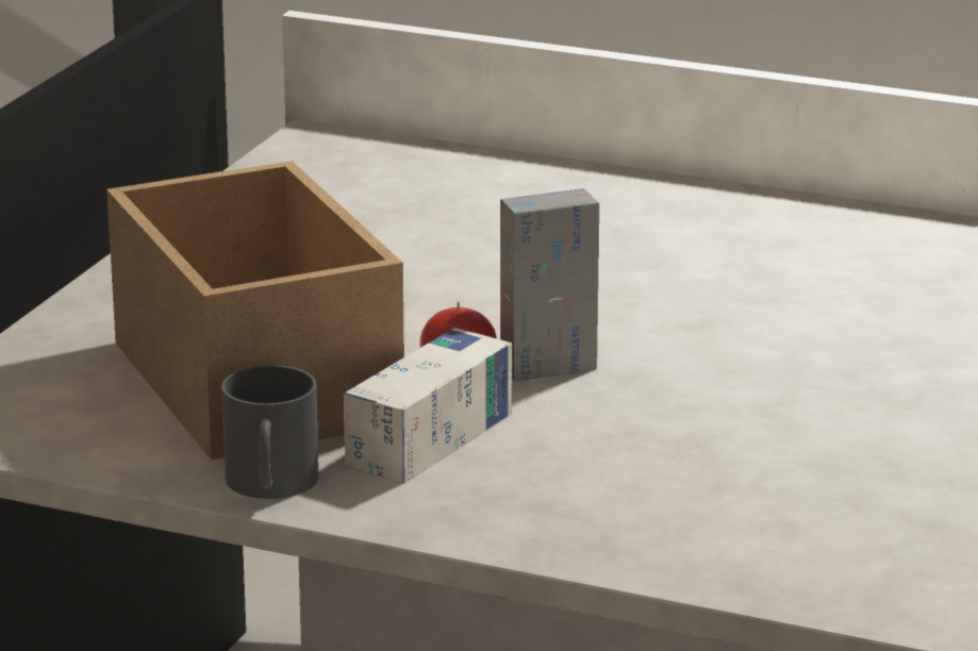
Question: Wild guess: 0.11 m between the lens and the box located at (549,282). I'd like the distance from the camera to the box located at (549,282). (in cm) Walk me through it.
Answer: Physical size ≈ 18.6 cm
Edge pixels: (550, 193), (550, 374)
Apparent size = 374 - 193 = 181 px
Focal length ≈ 3110 px
Depth = focal length × physical size / apparent size = 3110 × 18.6 / 181 = 319.6 cm
